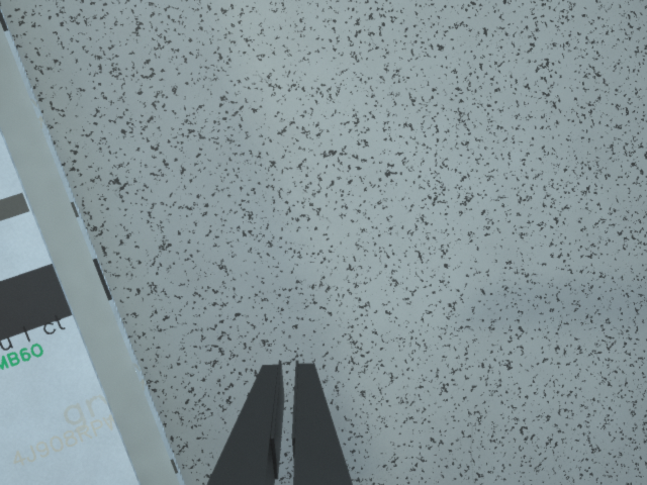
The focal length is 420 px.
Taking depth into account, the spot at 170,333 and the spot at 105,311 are 0.024m apart.
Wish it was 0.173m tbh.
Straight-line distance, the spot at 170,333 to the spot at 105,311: 0.024m.
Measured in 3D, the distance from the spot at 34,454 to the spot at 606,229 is 0.222m.
